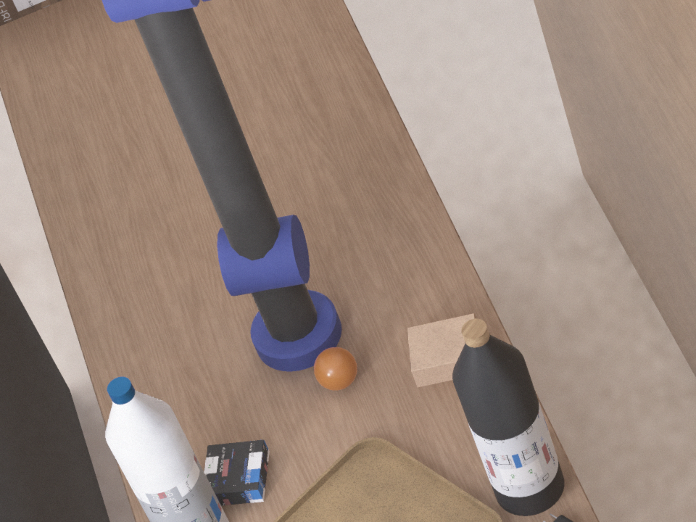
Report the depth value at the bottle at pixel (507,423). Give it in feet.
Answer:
9.7 ft
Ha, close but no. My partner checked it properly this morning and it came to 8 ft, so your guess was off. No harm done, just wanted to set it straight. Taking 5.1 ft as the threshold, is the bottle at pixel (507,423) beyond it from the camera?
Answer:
yes
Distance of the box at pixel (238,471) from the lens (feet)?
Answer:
8.7 ft
